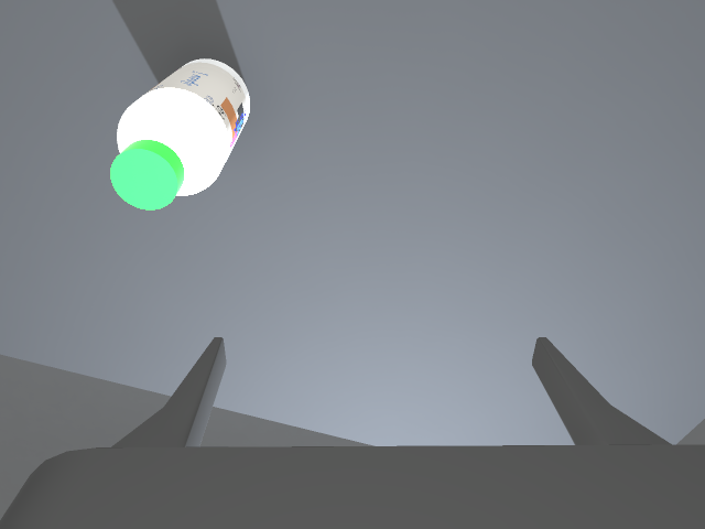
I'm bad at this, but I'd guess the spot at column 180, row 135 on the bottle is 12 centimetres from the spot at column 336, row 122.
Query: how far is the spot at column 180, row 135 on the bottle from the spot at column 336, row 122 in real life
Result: 15.1 centimetres
